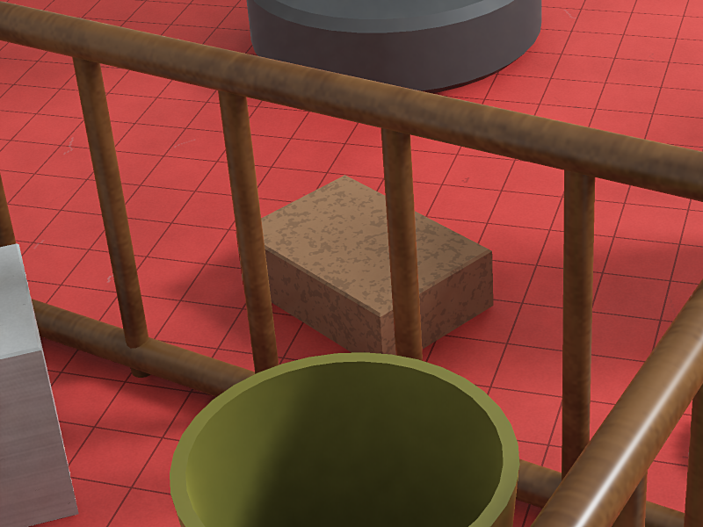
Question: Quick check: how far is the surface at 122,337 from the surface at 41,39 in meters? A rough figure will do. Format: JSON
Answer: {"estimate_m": 0.1}

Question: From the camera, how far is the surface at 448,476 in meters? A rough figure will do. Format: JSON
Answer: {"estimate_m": 0.32}

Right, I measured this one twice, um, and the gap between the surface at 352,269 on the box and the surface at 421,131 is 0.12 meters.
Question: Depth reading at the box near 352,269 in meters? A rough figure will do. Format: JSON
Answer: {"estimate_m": 0.48}

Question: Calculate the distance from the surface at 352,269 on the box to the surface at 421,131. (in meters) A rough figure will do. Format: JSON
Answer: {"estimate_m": 0.12}

